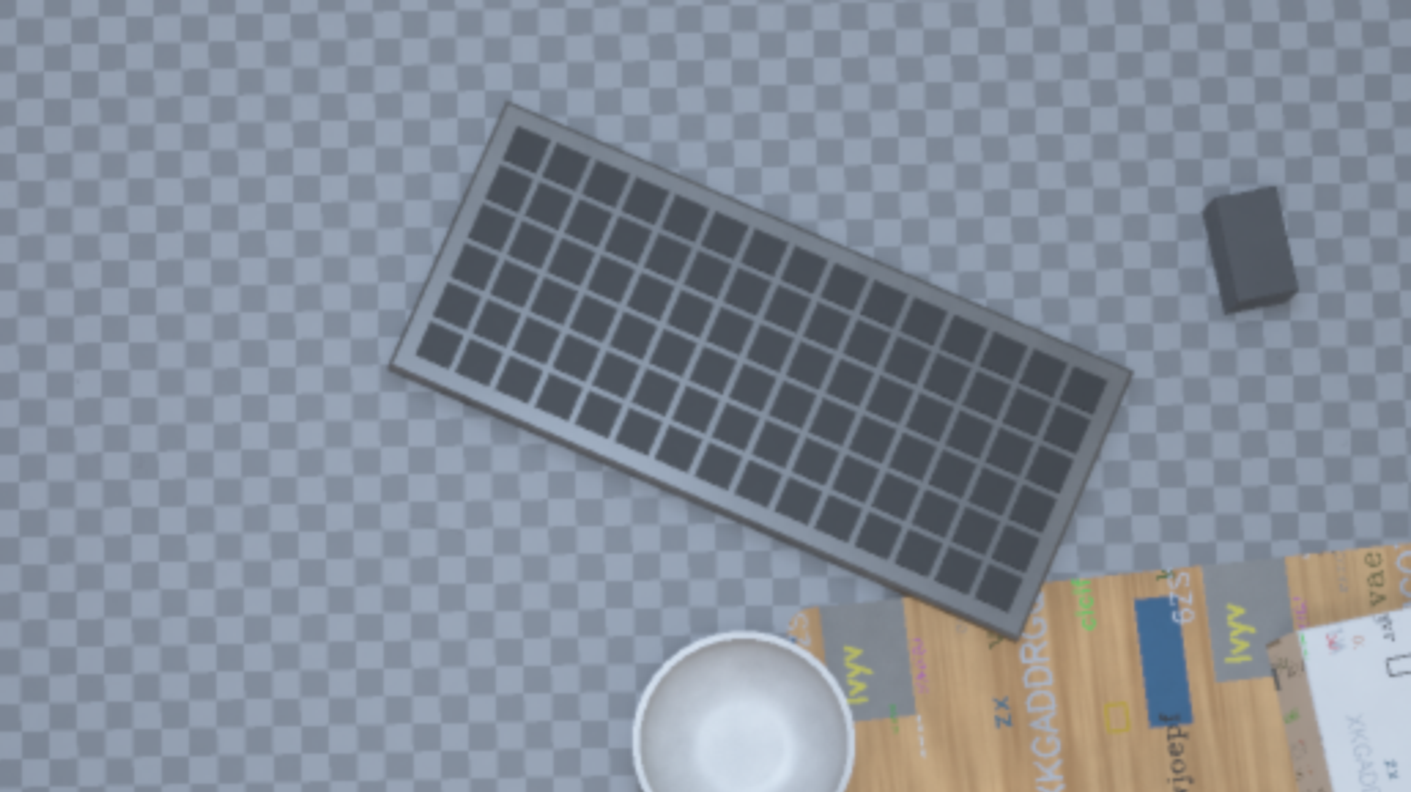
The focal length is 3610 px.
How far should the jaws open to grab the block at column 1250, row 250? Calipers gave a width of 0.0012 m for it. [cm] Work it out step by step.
0.0012 m can't be right, so I'll go by the picture.
Depth ≈ 157.7 cm
Edges: (1211, 258), (1286, 242)
Span in the image = √((1286 − 1211)² + (258 − 242)²) = 77 px
Physical span = depth × span in the image ÷ focal length = 157.7 × 77 ÷ 3610 = 3.4 cm
